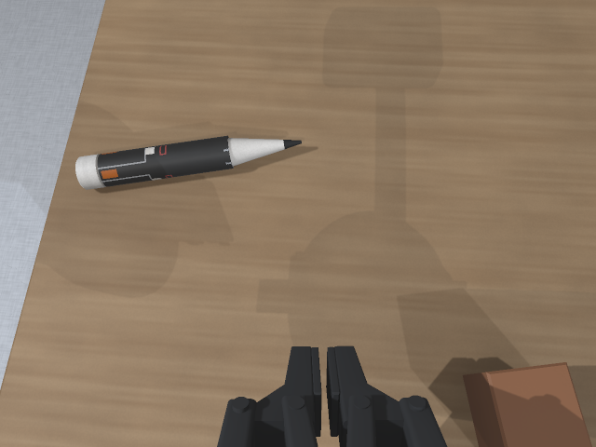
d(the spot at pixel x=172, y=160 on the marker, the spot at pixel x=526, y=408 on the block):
7.7 inches
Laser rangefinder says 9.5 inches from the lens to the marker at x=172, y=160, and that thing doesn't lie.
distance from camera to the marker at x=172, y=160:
9.5 inches
